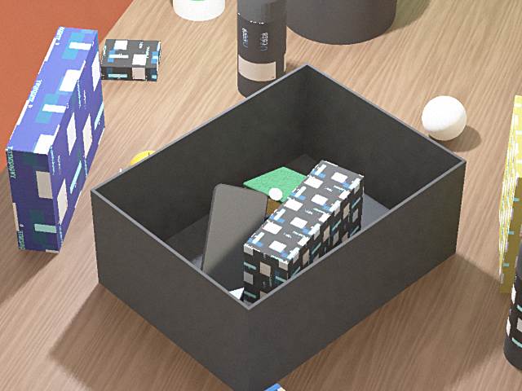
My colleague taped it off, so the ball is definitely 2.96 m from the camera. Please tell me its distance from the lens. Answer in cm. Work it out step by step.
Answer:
Depth ≈ 296.0 cm (as stated)
No estimate is needed, so the answer is 296.0 cm.
